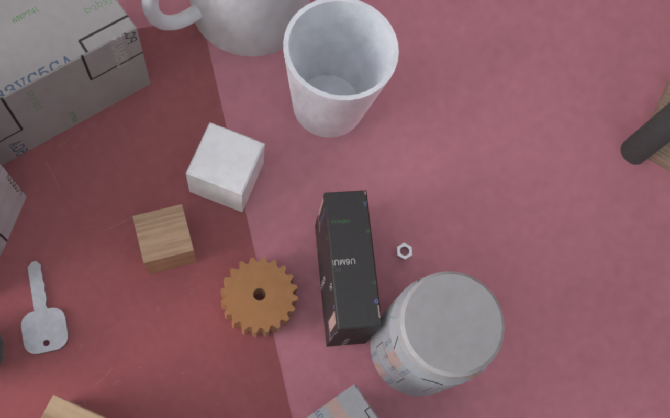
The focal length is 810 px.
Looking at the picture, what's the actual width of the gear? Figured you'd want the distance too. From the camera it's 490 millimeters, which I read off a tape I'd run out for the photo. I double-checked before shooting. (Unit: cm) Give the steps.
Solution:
Distance ≈ 49.0 cm, as given
Opposite edges: (223, 299), (294, 295)
Apparent span = √((294 - 223)² + (299 - 295)²) = 71 px
True span = distance × apparent span / focal length = 49.0 × 71 / 810 = 4.3 cm
